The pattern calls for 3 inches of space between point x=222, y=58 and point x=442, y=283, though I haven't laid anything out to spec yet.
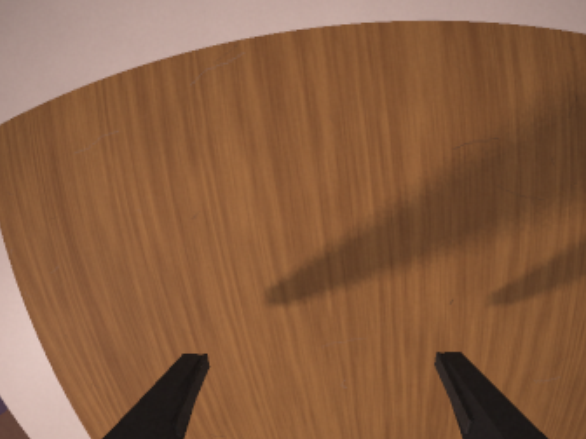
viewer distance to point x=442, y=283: 4.5 inches.
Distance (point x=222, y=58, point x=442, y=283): 3.9 inches.
